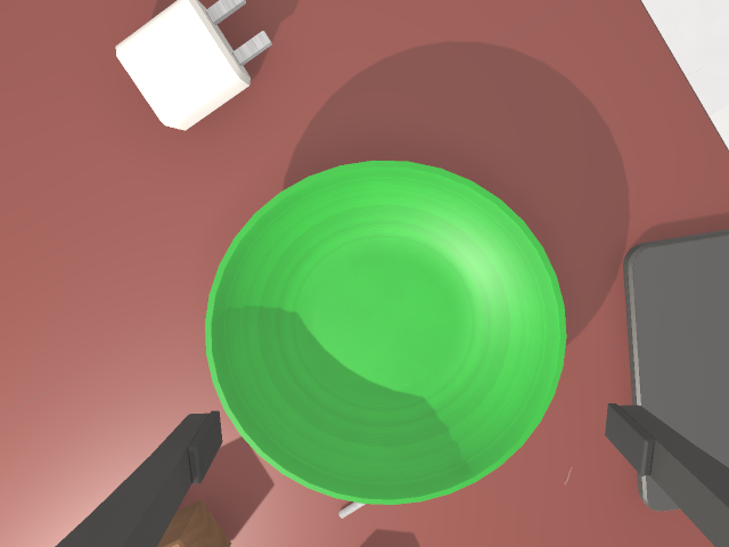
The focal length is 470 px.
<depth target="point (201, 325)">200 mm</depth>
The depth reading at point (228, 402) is 177 mm.
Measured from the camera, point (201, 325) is 200 mm away.
